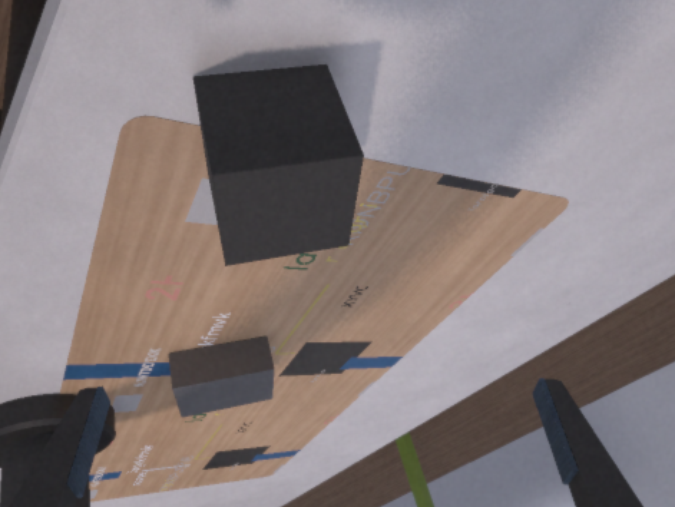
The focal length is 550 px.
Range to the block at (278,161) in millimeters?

approximately 179 millimeters

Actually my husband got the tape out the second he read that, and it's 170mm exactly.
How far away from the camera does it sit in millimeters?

170 millimeters

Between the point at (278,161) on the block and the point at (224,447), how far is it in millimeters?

approximately 413 millimeters

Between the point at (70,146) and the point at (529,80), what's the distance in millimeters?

approximately 185 millimeters

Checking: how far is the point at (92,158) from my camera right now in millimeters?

approximately 208 millimeters

